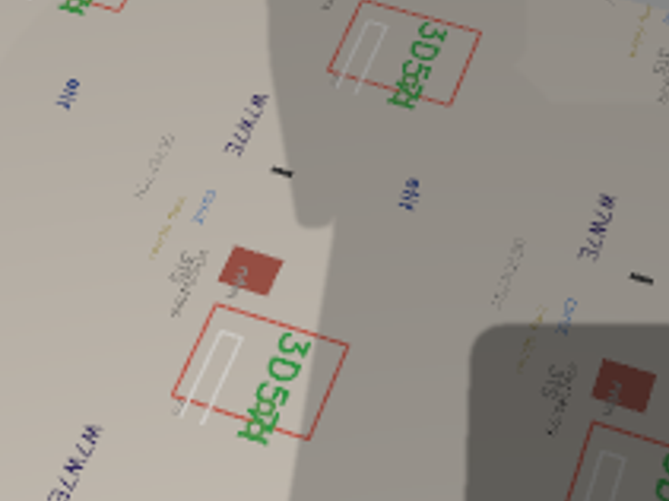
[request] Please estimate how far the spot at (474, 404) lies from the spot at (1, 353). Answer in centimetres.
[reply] The distance is about 9.5 centimeters.
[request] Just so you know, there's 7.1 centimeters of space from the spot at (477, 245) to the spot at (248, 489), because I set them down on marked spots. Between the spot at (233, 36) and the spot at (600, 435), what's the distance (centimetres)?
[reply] 13.2 centimeters
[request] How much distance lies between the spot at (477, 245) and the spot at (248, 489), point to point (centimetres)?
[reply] According to the information above, 7.1 centimeters.
